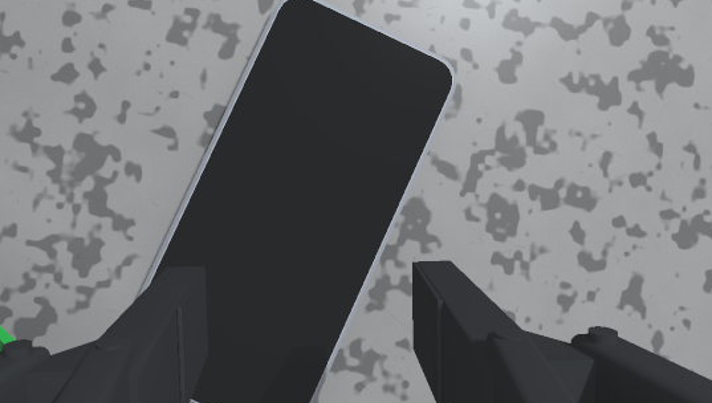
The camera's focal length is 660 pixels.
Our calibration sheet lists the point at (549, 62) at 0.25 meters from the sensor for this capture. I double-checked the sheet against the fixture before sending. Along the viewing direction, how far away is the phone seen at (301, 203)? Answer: Roughly 0.231 meters.
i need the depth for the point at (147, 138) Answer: Roughly 0.231 meters.
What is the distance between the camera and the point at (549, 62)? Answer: 0.25 meters.
